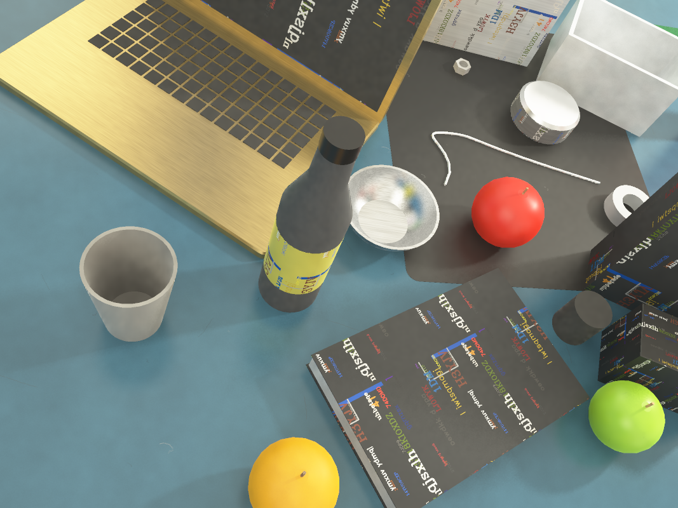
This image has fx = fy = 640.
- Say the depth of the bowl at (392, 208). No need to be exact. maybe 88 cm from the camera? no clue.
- 71 cm
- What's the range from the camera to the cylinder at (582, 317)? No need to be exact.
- 64 cm
